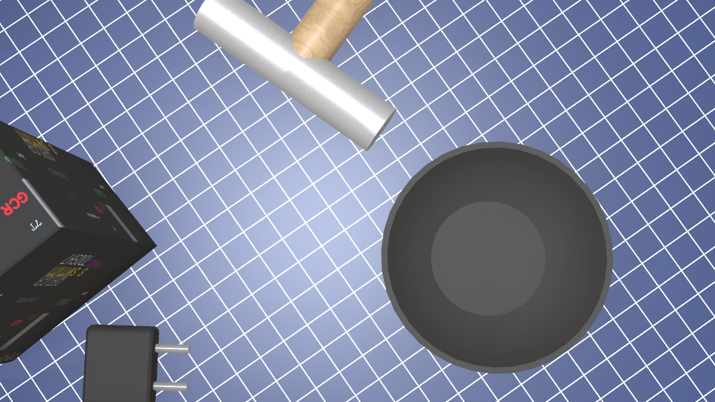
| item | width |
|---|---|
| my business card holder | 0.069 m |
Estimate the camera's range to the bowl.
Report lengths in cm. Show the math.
Actual size ≈ 11.2 cm
Opposite edges: (393, 205), (600, 309)
Size in pixels = sqrt((600 - 393)^2 + (309 - 205)^2) = 232 px
Focal length ≈ 970 px
Distance from the camera = focal length * actual size / size in pixels = 970 * 11.2 / 232 = 46.8 cm
